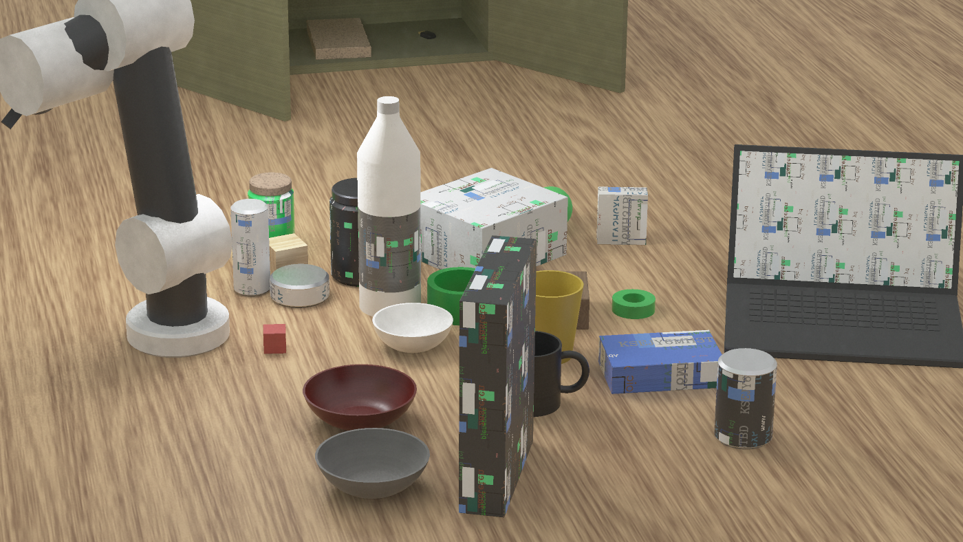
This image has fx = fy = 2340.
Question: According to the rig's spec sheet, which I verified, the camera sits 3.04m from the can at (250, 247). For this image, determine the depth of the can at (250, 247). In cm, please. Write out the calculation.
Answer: Distance from the camera = 304.0 cm (given)
So the depth is 304.0 cm.
